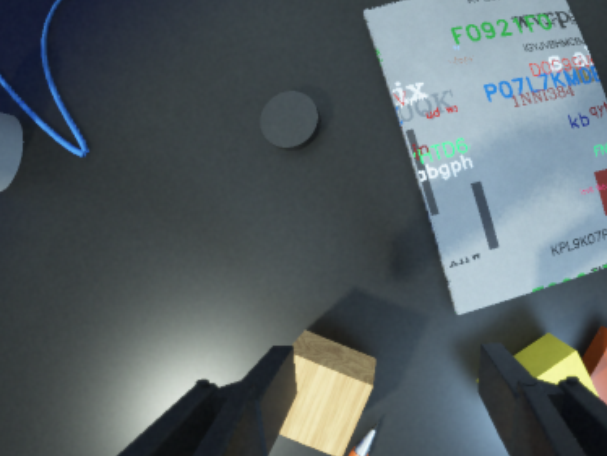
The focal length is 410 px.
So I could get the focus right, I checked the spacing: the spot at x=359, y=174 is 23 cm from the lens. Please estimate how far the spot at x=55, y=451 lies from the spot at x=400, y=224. 34.1 cm
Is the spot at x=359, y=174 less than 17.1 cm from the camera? Nope
